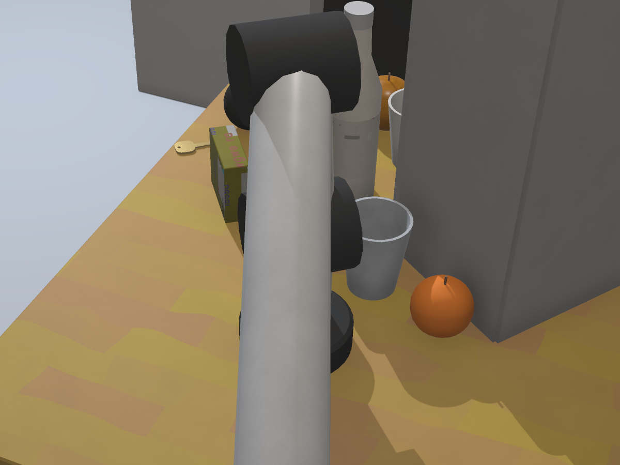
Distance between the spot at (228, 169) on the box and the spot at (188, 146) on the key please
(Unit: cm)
17cm
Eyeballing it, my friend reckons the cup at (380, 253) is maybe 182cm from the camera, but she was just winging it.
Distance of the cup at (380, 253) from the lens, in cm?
103cm
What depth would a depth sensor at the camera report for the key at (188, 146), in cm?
128cm
